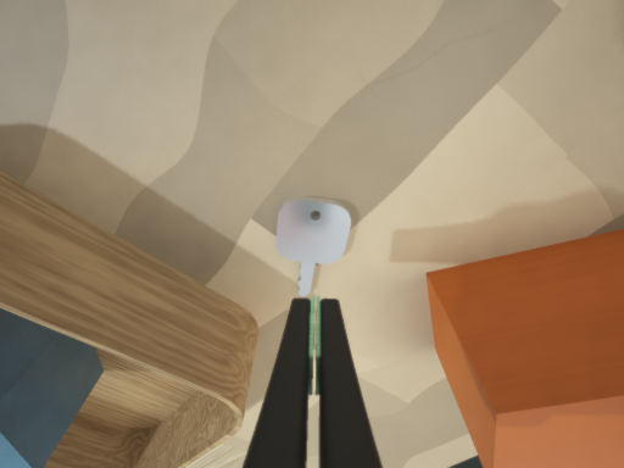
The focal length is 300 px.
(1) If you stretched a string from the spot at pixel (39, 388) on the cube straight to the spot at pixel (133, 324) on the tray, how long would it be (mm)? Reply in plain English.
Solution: About 59 millimetres apart.
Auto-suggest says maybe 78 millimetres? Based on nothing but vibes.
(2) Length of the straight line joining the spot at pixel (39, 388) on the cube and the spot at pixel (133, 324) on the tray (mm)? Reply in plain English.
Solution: Around 59 millimetres.
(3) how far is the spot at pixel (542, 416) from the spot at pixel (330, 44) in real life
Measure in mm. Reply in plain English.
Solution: Estimated: 117 millimetres.
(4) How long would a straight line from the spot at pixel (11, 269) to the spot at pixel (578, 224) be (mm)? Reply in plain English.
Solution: Estimated: 194 millimetres.
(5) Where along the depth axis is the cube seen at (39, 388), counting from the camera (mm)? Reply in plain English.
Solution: Close to 119 millimetres.
